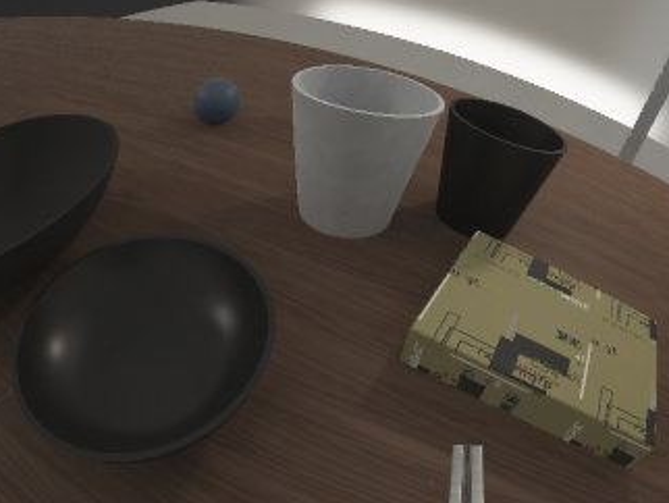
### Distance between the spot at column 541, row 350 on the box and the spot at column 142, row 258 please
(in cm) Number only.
20.3

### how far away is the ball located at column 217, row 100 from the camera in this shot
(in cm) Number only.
36.4

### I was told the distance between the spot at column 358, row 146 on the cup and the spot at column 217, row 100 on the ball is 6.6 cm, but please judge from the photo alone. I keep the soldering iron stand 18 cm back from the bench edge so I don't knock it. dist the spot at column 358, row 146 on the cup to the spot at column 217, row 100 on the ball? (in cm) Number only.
19.1

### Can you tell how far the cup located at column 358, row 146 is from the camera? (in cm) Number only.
23.1

